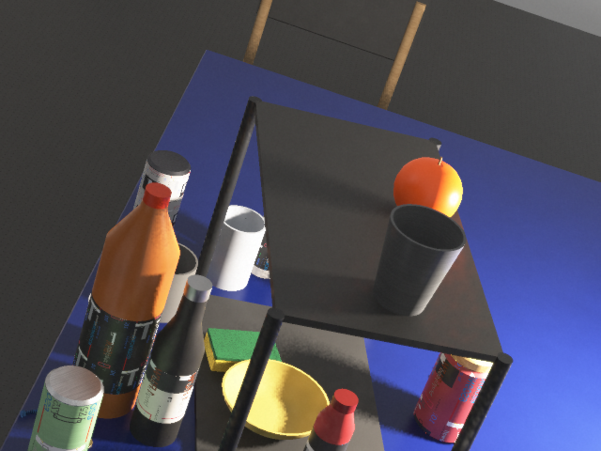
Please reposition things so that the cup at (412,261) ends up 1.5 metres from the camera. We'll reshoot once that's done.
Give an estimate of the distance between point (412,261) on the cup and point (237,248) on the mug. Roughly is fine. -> 0.6 metres
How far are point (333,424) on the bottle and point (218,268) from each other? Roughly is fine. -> 0.4 metres
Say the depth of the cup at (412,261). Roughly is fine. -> 1.3 metres
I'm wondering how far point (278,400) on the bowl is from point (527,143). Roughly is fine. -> 3.3 metres
